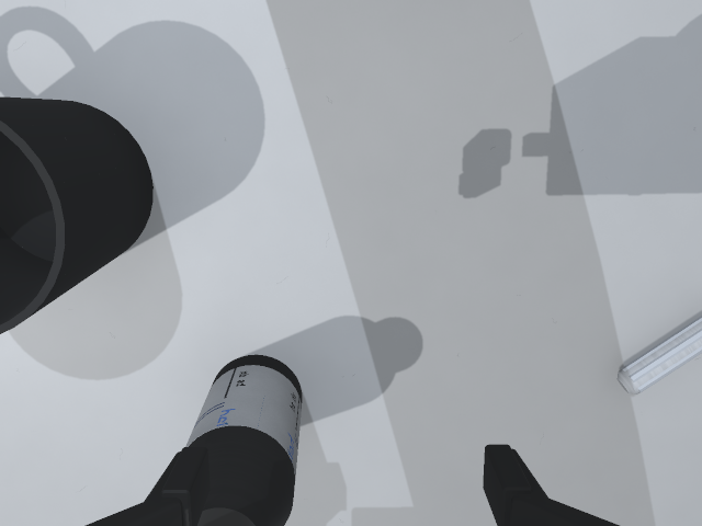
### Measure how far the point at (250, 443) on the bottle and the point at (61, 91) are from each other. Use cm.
19.8

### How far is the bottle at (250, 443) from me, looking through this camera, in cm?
25.6

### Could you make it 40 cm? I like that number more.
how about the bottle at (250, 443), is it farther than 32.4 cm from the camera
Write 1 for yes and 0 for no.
0

